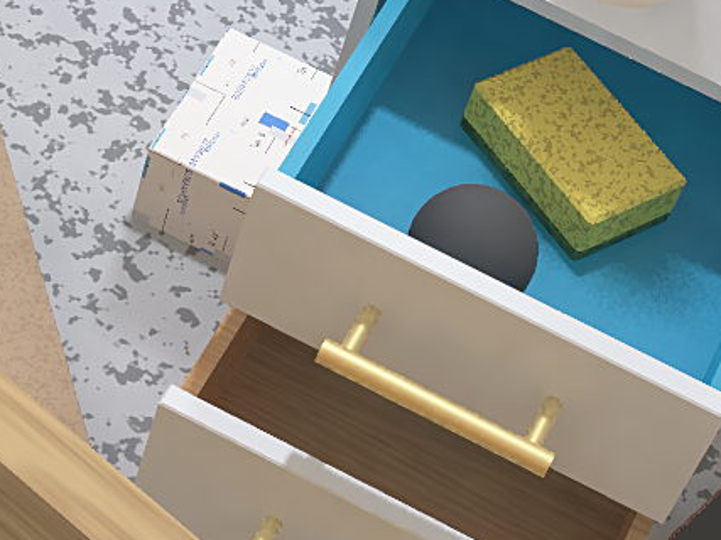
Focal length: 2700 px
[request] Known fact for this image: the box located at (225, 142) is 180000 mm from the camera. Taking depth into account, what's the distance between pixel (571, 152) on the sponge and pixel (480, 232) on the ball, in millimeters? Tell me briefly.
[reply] They're about 93 mm apart.
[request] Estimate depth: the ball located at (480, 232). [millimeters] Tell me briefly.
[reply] 1132 mm.
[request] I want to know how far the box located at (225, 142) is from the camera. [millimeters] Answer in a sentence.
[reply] I think there's been a mix-up: it looks like 1387 mm, not 180000 mm.
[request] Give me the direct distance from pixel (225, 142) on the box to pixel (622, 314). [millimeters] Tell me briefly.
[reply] Roughly 281 mm in a straight line.
